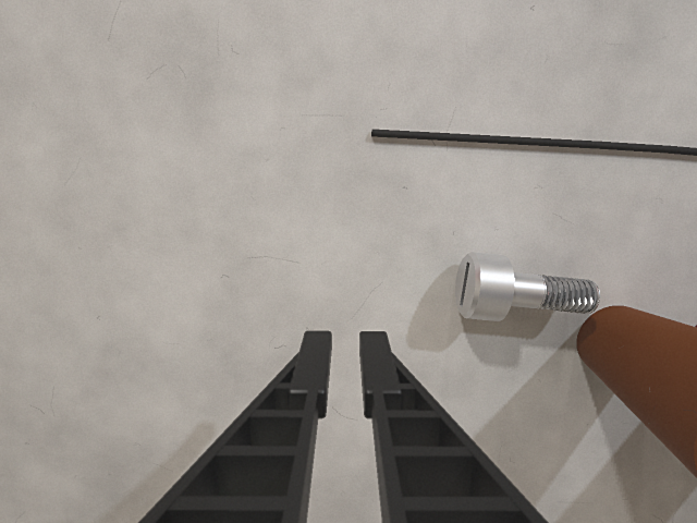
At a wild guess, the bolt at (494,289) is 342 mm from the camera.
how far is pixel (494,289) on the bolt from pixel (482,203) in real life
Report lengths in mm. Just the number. 57
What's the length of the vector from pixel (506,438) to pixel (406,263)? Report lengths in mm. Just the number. 143
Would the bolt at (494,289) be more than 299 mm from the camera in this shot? no
